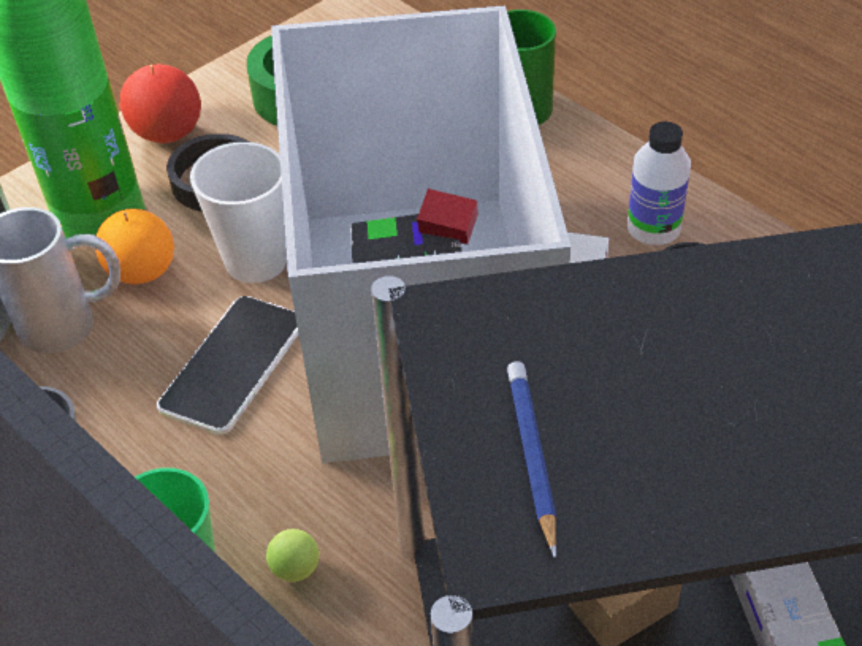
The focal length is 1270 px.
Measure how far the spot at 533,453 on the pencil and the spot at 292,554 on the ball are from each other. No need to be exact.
Around 33cm
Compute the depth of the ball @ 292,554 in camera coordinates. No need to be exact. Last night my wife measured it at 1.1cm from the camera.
Roughly 95cm. The 1.1cm figure must have the wrong number or unit.
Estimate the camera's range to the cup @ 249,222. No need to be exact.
Around 111cm
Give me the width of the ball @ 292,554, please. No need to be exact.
Around 4cm
